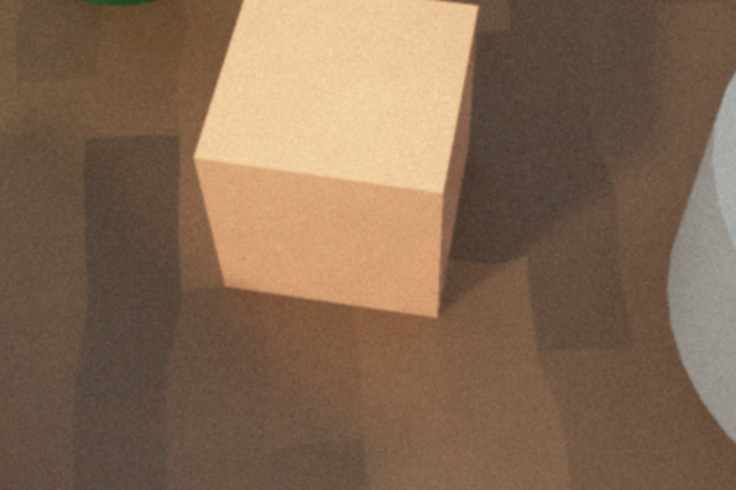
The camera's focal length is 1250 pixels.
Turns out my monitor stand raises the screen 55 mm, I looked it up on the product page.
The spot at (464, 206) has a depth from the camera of 288 mm.
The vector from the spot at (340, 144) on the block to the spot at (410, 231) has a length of 22 mm.
